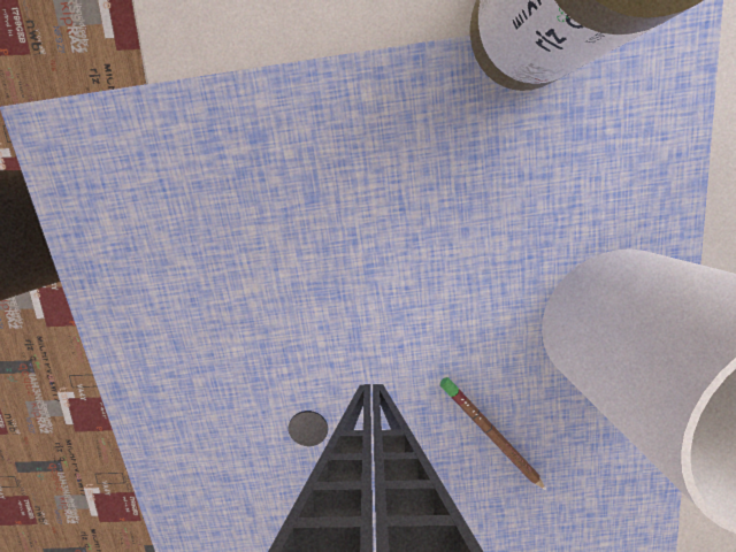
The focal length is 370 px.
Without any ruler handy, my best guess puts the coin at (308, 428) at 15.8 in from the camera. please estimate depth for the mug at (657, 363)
approximately 5.4 in
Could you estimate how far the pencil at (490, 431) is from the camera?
approximately 9.1 in
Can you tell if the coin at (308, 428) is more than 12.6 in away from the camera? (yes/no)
no
